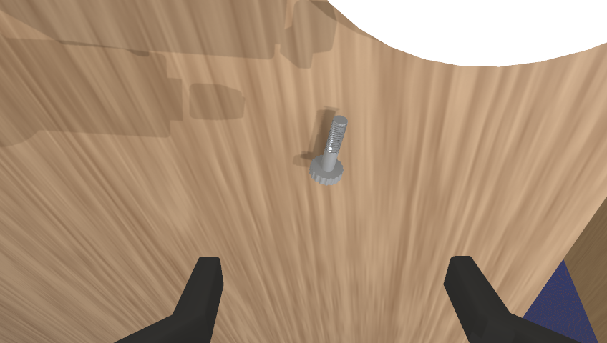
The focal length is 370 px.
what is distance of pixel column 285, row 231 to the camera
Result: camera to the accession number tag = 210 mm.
281 mm
